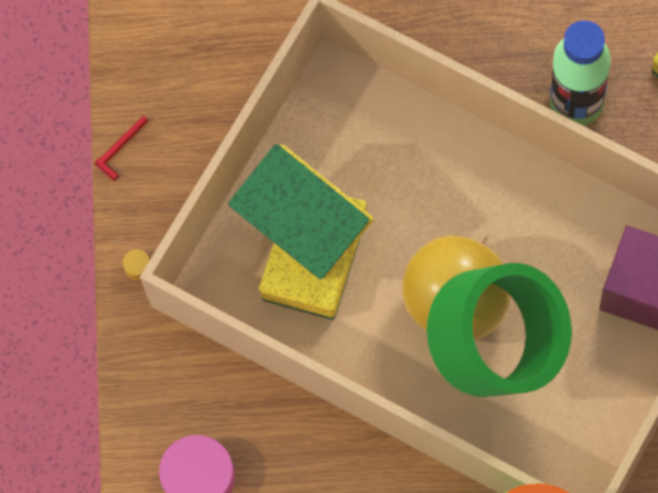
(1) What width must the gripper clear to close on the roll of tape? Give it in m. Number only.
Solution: 0.1
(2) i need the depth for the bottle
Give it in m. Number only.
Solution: 1.9
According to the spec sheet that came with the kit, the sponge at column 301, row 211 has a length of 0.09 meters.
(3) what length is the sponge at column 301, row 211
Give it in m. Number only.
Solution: 0.09
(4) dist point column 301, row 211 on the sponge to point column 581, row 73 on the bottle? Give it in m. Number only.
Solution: 0.23
